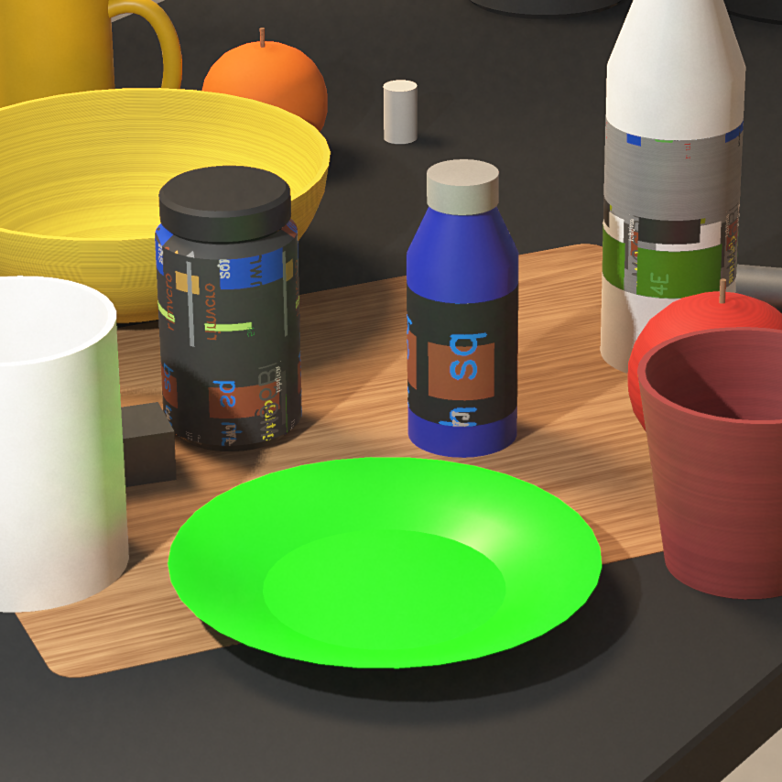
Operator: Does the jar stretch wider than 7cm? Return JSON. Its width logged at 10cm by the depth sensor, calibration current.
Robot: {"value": true}
